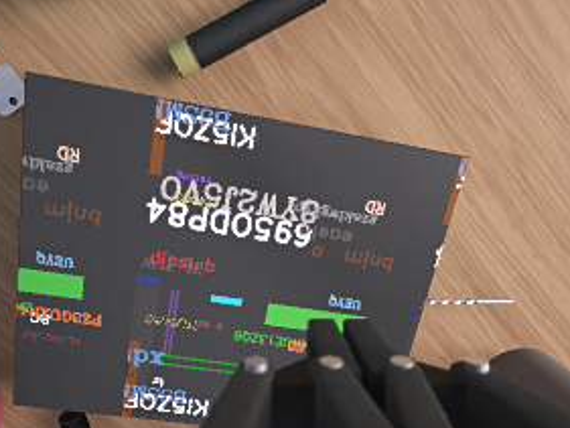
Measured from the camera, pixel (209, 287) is 23.8 cm away.
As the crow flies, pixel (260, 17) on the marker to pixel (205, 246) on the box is 11.3 cm.
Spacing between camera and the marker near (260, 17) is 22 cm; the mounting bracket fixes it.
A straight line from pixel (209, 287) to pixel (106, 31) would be 13.3 cm long.
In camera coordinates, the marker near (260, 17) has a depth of 22 cm.
